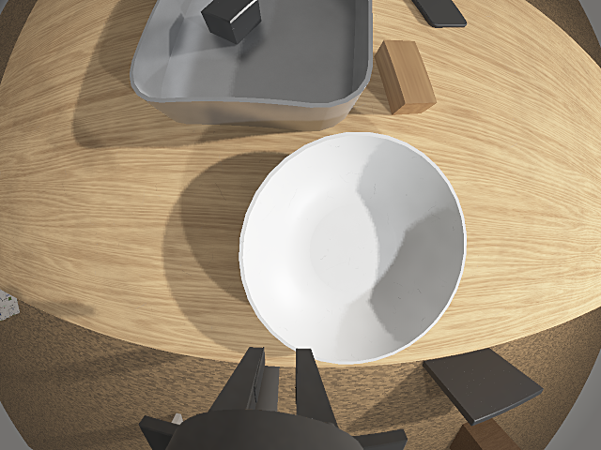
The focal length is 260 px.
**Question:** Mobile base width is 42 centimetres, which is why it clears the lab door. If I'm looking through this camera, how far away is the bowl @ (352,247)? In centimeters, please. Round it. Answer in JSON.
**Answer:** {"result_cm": 22}

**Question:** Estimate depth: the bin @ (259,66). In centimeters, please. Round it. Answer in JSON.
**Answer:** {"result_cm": 21}

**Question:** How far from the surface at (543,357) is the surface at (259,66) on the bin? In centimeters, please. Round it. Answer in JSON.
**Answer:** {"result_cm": 280}

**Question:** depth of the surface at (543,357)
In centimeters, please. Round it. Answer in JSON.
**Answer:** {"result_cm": 131}

